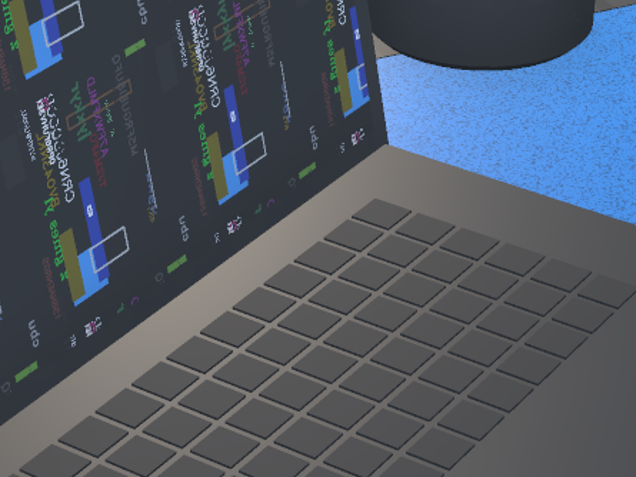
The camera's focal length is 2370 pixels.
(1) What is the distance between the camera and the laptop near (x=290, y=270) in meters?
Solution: 0.846 meters.
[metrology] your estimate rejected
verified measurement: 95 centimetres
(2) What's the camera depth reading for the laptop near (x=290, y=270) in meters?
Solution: 0.95 meters.
